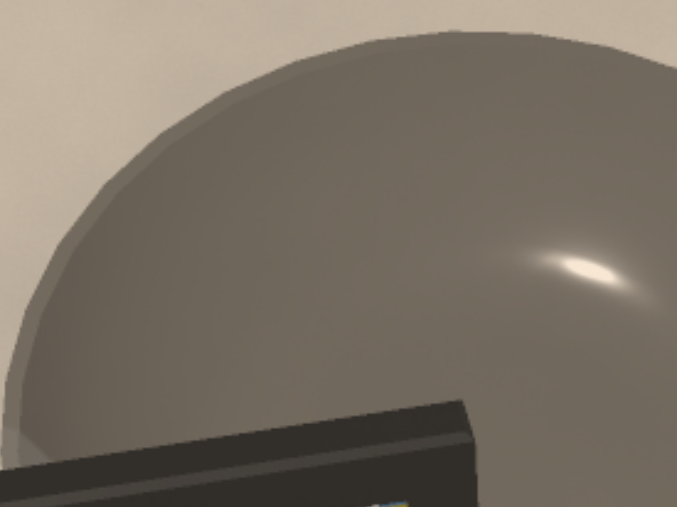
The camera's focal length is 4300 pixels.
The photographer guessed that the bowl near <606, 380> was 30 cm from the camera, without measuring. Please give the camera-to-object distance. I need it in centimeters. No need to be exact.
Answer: 78 cm
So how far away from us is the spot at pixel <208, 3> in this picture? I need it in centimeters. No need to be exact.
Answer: 83 cm
